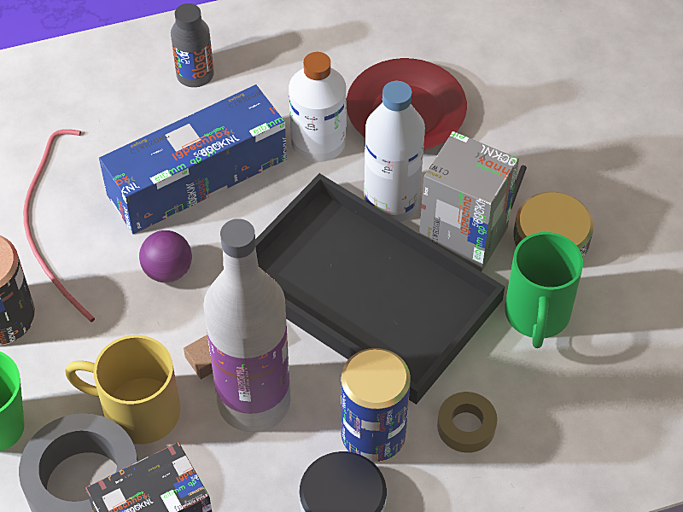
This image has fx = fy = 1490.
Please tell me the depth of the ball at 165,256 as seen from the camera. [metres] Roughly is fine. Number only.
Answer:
1.6
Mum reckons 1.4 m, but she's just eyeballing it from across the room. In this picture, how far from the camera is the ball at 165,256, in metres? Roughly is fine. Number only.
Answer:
1.6
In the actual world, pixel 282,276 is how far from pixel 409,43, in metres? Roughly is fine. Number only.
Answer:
0.4
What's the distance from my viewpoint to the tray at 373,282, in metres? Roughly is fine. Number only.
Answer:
1.6
